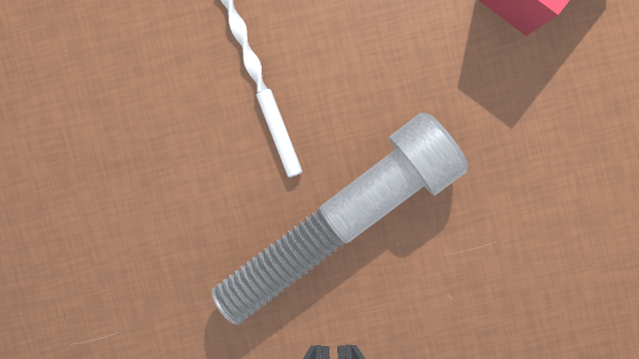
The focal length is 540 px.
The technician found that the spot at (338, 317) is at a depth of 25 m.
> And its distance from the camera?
It looks closer to 24.7cm, so I'd double-check that 25 m.
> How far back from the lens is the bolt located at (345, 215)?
Approx. 21.9cm
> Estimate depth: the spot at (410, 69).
Approx. 23.9cm
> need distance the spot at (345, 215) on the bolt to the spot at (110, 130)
Approx. 11.7cm
